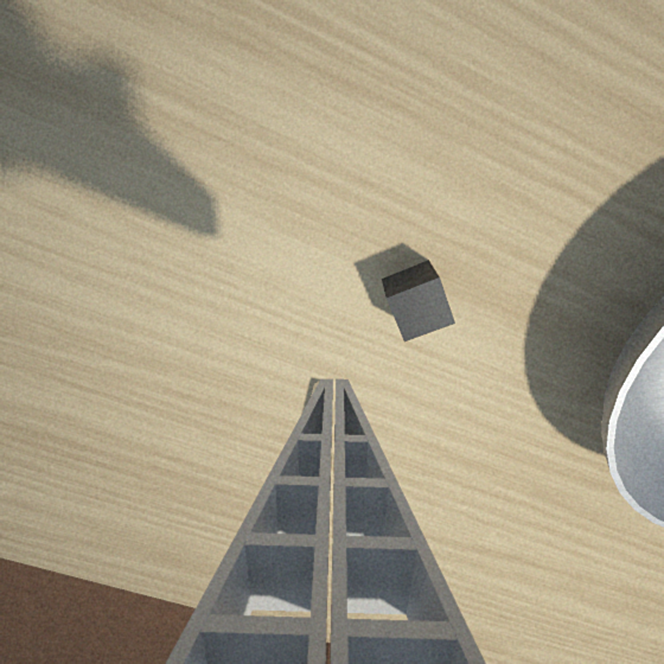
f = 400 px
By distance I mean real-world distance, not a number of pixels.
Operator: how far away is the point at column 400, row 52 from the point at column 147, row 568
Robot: approx. 379 mm
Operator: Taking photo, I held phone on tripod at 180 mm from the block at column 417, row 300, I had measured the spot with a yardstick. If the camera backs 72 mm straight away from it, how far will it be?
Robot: 252 mm
